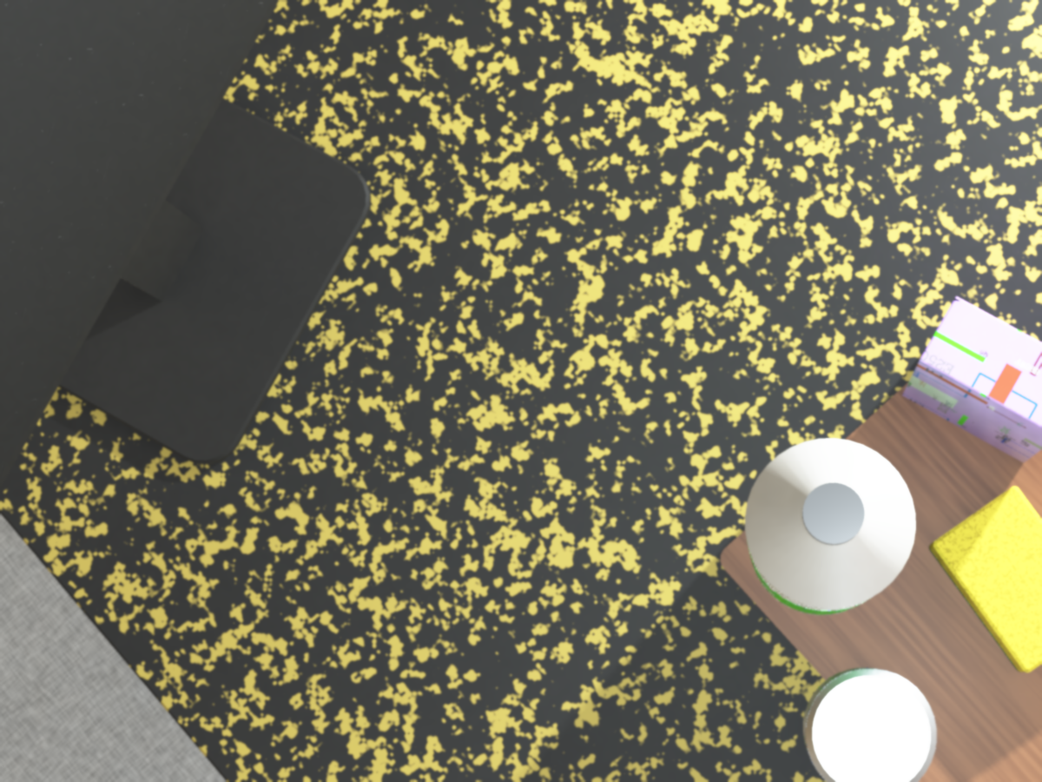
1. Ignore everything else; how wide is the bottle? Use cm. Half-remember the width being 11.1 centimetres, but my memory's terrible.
~8.6 centimetres
